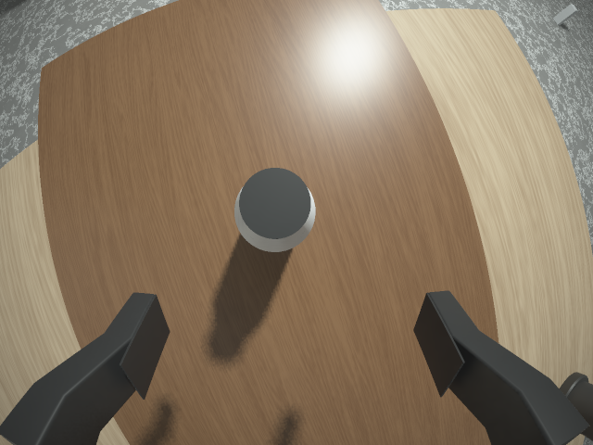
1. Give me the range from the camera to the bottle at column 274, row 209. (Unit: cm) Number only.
12
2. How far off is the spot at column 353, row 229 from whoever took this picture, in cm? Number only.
23.9
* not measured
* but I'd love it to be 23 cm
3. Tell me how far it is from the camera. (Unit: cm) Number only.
23.9
